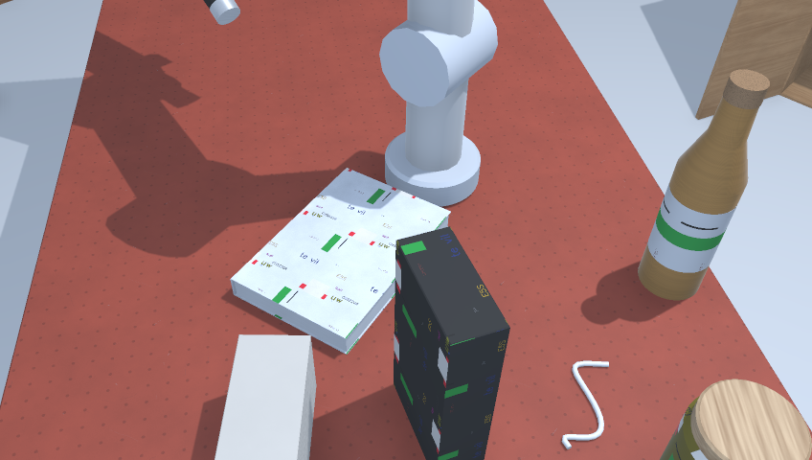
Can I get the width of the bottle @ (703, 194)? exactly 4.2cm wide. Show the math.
Real size = 4.2 cm, as given
There's nothing to calculate: the width is 4.2 cm.
